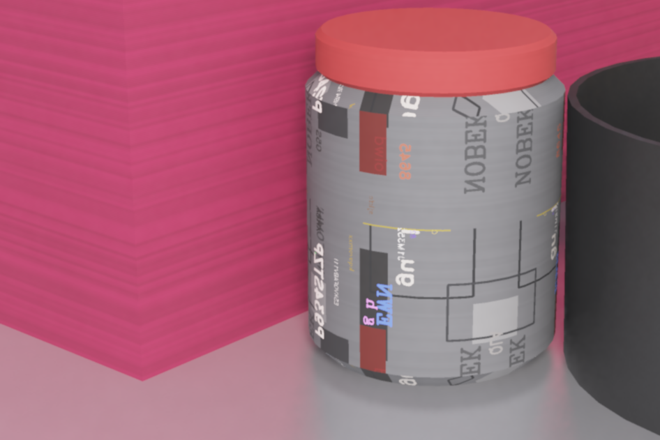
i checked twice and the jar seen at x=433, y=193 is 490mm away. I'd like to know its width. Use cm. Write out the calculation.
Depth: about 49.0 cm (given)
Edges: (307, 196), (560, 196)
Apparent size = 560 - 307 = 253 px
Focal length: about 1420 px
True size = depth * apparent size / focal length = 49.0 * 253 / 1420 = 8.7 cm
